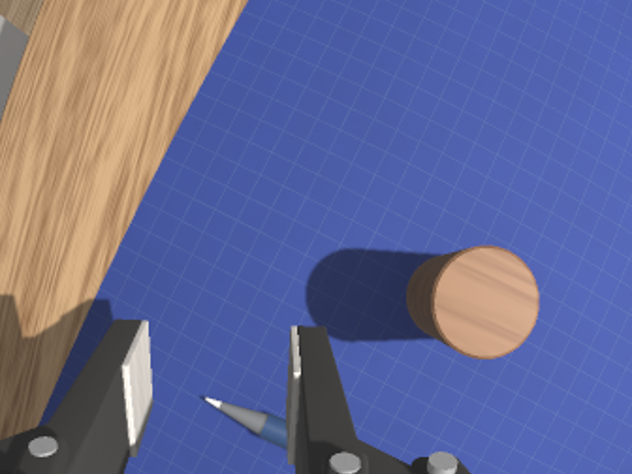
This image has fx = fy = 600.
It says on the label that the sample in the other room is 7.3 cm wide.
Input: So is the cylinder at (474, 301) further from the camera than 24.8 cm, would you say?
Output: nope
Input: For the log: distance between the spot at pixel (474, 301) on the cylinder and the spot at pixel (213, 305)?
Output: Estimated: 13.2 cm.
